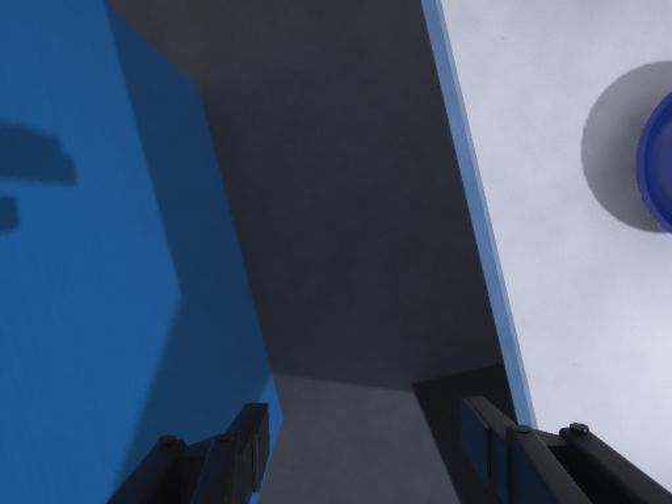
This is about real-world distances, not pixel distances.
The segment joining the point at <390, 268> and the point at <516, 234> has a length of 29 inches.
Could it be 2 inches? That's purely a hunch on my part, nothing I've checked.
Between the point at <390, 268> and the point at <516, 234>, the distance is 29 inches.
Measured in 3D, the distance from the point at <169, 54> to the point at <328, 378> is 29 inches.
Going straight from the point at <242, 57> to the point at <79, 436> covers 32 inches.
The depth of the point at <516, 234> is 9 inches.
